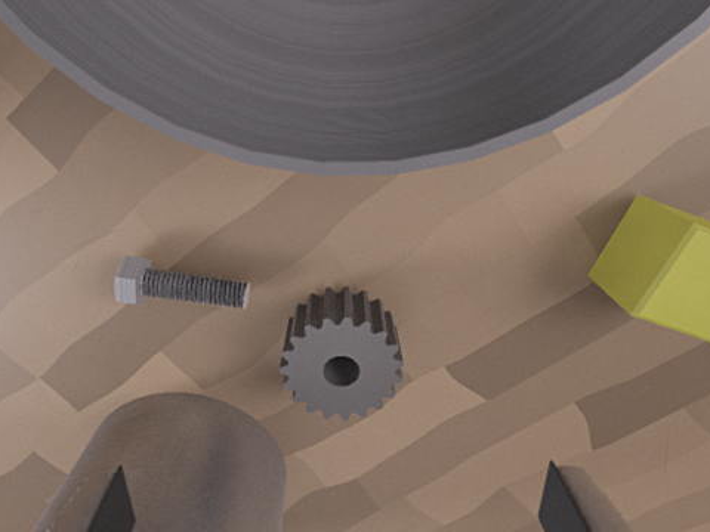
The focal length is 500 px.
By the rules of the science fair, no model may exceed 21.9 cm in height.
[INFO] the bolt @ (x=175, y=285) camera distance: 16.6 cm
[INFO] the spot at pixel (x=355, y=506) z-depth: 22.4 cm
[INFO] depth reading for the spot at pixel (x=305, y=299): 18.2 cm
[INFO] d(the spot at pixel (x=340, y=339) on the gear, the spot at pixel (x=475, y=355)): 6 cm
